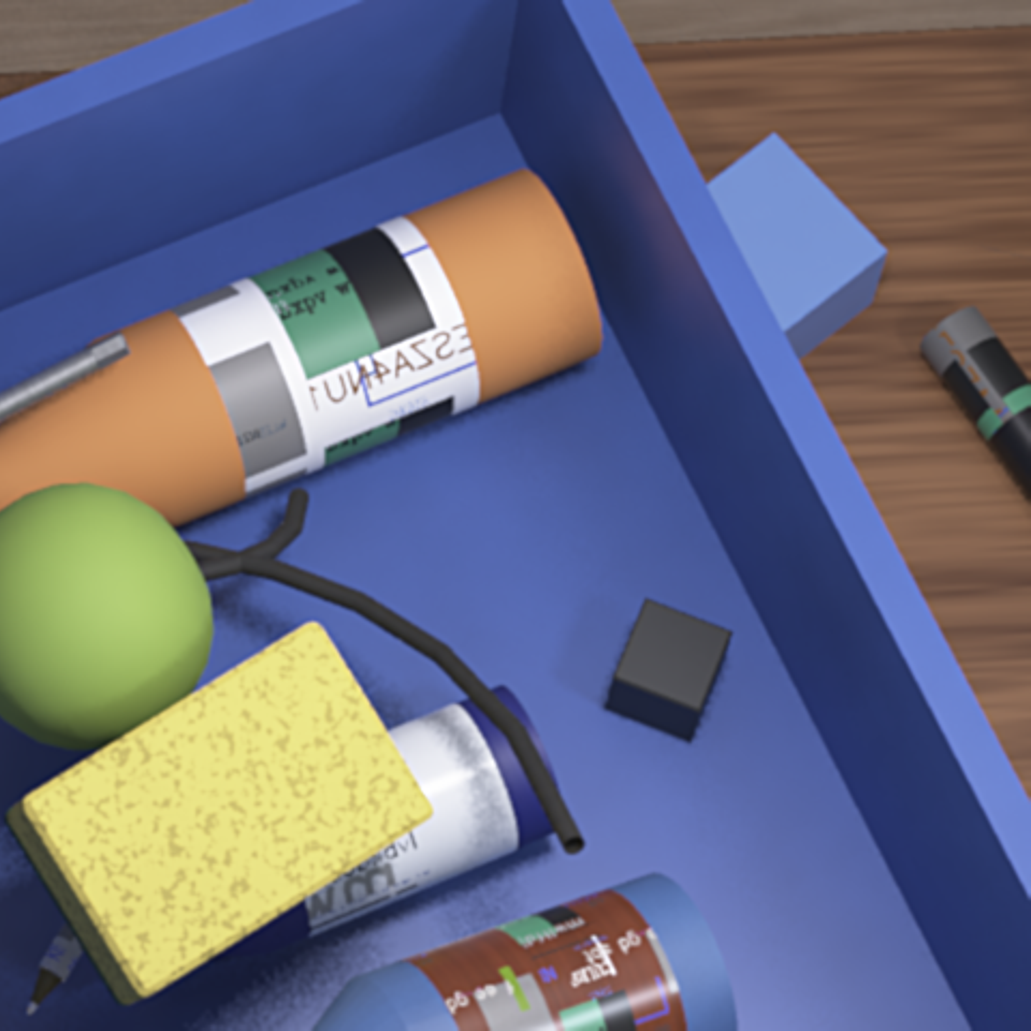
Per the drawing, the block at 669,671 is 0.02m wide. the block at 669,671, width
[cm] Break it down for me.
Physical size ≈ 2.0 cm (from the question)
Answer: 2.0 cm
